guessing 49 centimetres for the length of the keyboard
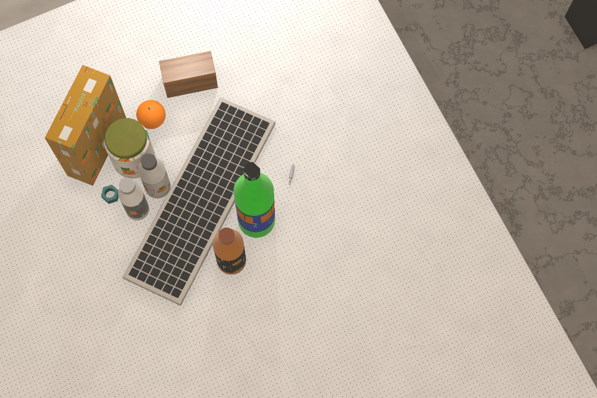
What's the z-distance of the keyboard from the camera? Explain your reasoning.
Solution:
Real span ≈ 43.2 cm
Opposite edges: (151, 291), (246, 109)
Apparent span = sqrt((246 - 151)^2 + (291 - 109)^2) = 205 px
Focal length ≈ 1050 px
Distance from the camera = focal length * real span / apparent span = 1050 * 43.2 / 205 = 221.3 cm
